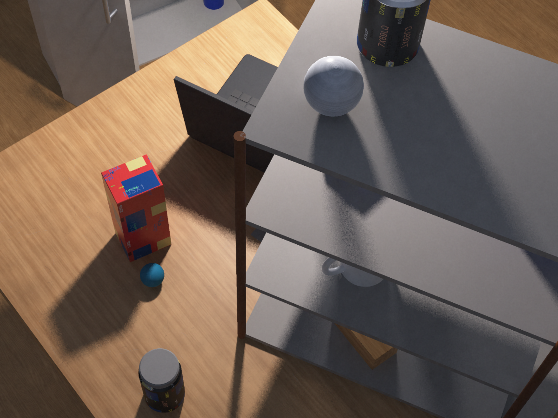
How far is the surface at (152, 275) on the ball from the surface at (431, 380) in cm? 47
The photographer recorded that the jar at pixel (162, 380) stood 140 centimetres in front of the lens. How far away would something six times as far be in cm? 840
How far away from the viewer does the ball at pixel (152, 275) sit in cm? 157
